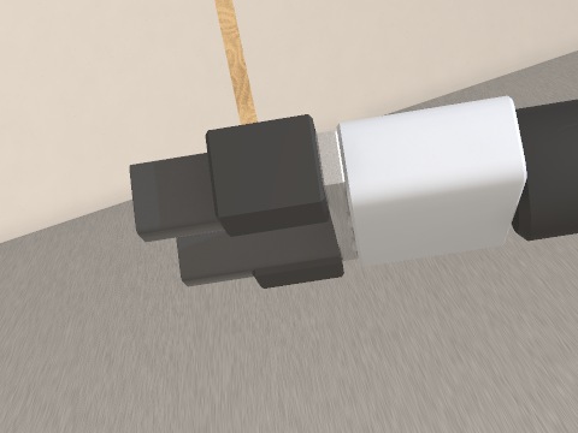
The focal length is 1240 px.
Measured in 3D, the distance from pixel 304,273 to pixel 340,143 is 0.086 meters.
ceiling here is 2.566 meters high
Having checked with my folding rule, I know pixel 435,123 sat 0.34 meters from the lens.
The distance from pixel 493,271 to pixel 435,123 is 2.024 meters.
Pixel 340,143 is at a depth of 0.342 meters.
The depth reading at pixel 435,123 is 0.34 meters.
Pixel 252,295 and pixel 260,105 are 1.267 meters apart.
